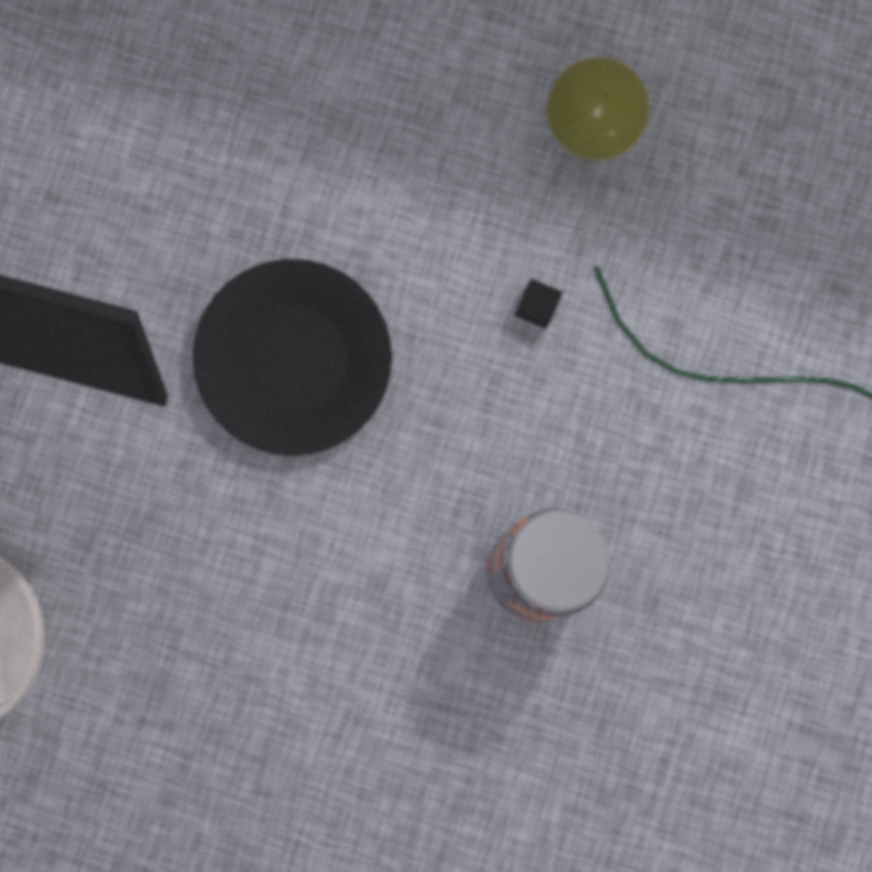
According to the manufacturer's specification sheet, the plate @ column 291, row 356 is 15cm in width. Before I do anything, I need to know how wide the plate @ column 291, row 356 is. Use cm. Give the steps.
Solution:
Actual span = 15.0 cm (as stated)
There's nothing to calculate: the width is 15.0 cm.
